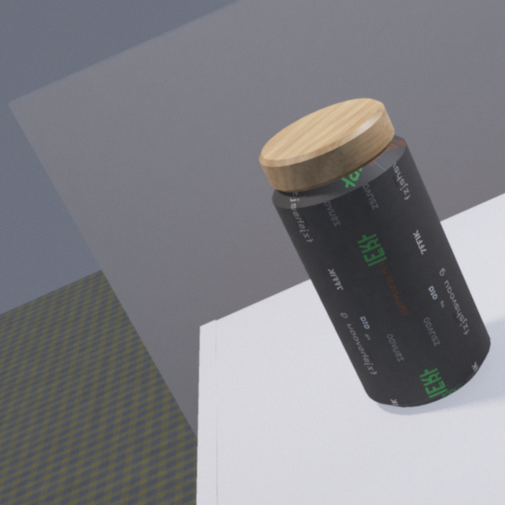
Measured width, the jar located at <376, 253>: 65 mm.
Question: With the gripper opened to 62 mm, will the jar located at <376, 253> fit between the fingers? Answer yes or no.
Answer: no

